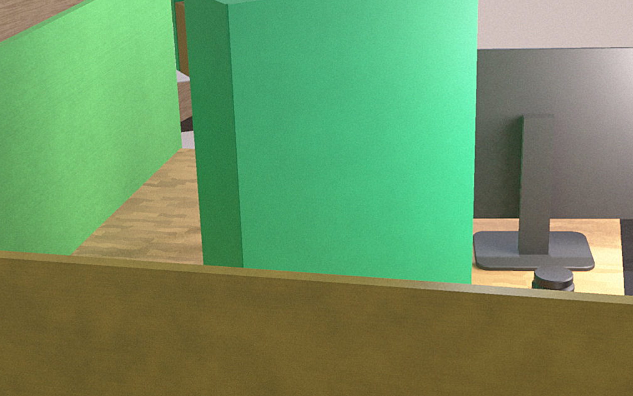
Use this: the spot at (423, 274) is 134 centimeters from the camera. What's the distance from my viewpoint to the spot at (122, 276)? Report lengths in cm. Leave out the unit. 94
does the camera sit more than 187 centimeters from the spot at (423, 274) no
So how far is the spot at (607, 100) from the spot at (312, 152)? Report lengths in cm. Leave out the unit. 46
